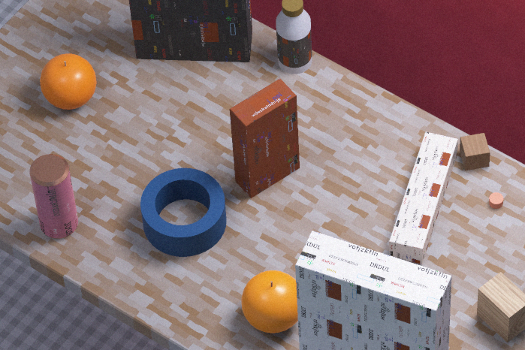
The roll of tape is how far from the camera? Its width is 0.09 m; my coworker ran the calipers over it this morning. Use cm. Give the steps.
Physical size = 9.0 cm (from the question)
Edge pixels: (142, 216), (225, 208)
Apparent size = sqrt((225 - 142)^2 + (216 - 208)^2) = 83 px
Focal length: about 2530 px
Distance = focal length * physical size / apparent size = 2530 * 9.0 / 83 = 274.3 cm
